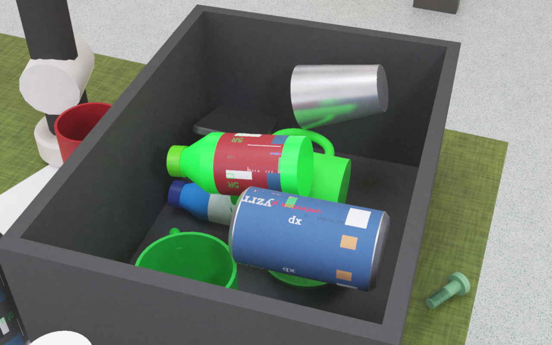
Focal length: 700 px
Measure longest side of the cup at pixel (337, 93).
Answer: 10 centimetres
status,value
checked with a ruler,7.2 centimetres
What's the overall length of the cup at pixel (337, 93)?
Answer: 7.2 centimetres
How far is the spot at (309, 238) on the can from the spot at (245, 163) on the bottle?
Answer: 7.8 centimetres
